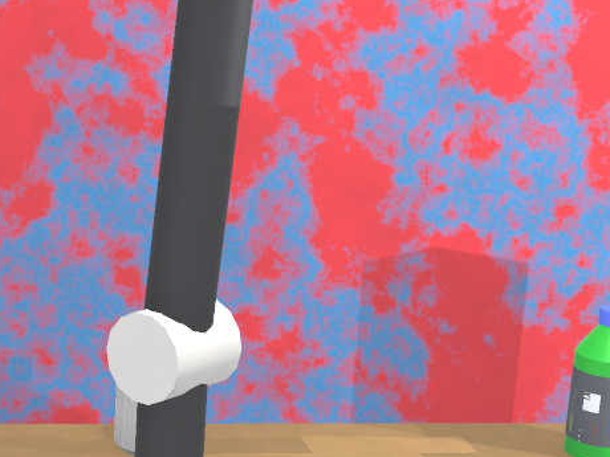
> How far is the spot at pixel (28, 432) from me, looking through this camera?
141 cm
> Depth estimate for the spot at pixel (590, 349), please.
143 cm
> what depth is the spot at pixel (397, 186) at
172 cm
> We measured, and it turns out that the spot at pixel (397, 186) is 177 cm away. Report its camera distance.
177 cm
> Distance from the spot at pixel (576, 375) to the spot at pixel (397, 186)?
36 cm
